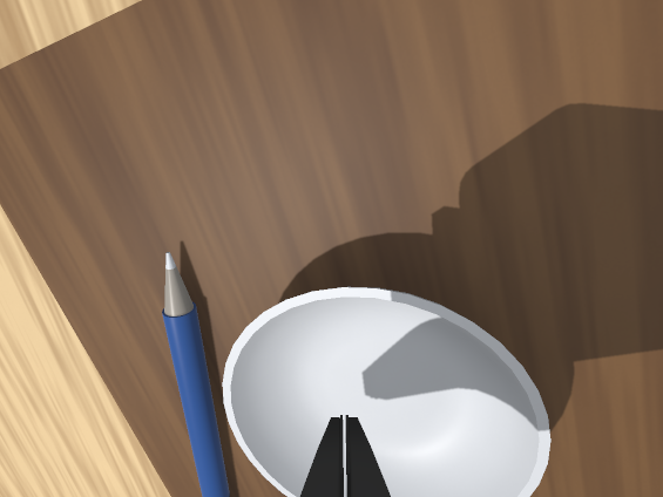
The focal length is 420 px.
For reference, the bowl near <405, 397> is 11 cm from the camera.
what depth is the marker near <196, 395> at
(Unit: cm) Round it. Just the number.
12

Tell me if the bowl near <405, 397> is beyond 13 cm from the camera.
No

